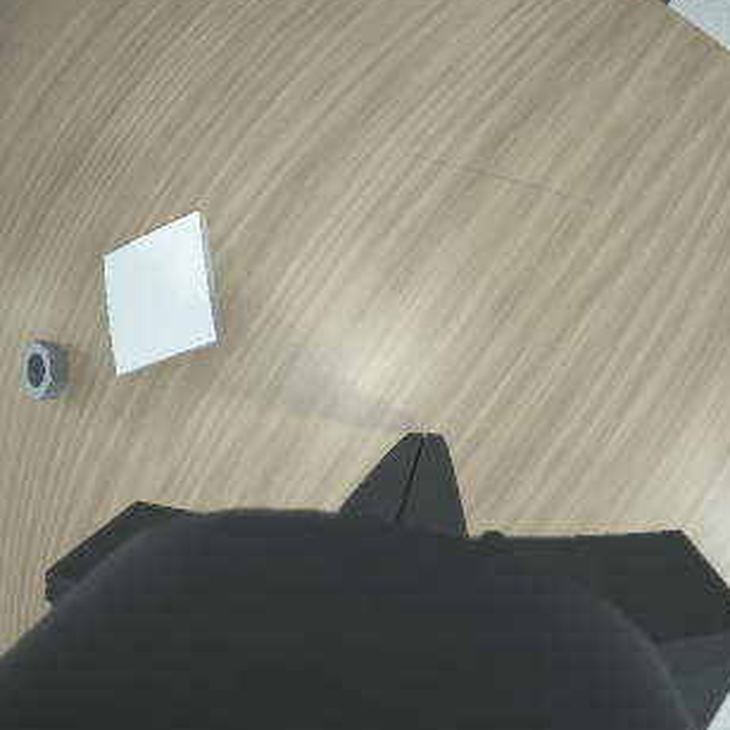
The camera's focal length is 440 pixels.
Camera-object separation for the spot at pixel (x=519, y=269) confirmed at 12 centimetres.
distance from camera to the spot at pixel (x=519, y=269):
12 centimetres.
